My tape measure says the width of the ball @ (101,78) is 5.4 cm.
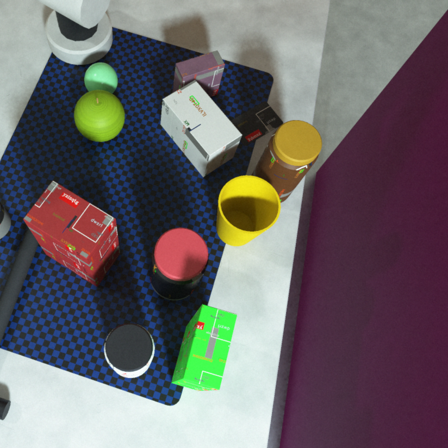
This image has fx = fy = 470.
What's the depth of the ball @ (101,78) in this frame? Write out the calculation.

Real size ≈ 5.4 cm (as stated)
Edges: (85, 76), (117, 78)
Size in the image = sqrt((117 - 85)^2 + (78 - 76)^2) = 32 px
Depth = focal length * real size / size in the image = 470 * 5.4 / 32 = 79.3 cm
